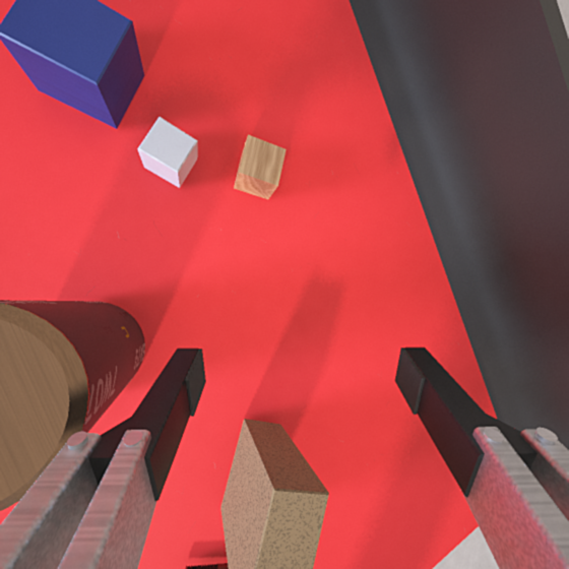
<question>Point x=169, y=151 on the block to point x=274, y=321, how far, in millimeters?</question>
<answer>147 millimetres.</answer>
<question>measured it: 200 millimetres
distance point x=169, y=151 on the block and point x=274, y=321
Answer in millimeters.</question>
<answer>200 millimetres.</answer>
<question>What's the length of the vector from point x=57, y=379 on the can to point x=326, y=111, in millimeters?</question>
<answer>384 millimetres.</answer>
